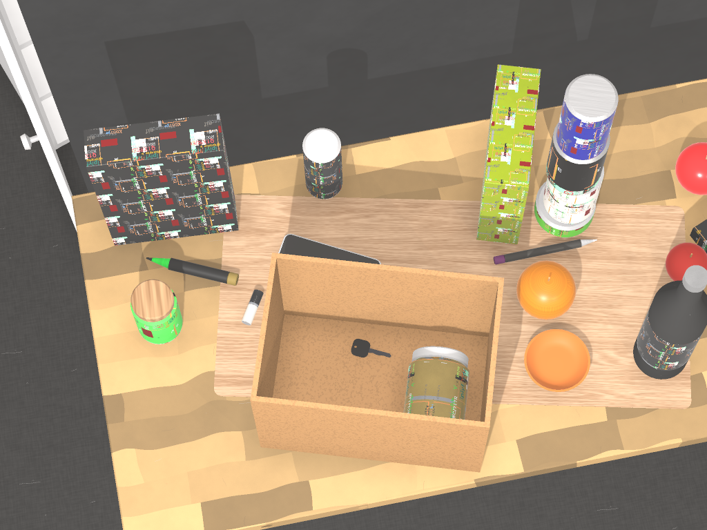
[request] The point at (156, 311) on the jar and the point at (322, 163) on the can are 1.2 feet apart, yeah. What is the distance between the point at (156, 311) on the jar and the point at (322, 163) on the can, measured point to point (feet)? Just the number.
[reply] 1.2
